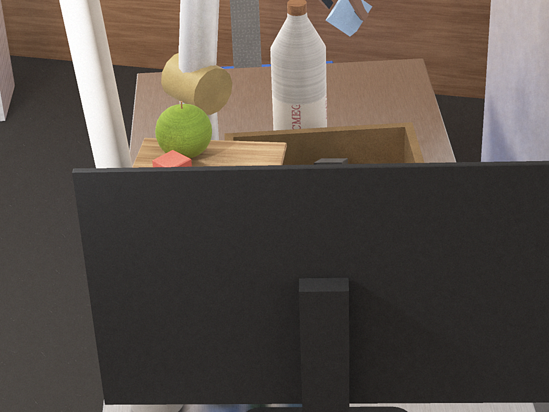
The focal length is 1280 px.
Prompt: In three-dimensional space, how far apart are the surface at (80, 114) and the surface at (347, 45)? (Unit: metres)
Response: 0.92

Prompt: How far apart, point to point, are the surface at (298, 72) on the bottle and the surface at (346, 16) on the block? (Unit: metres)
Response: 0.25

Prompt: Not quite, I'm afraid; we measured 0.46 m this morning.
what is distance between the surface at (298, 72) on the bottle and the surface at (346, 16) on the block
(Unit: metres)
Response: 0.46

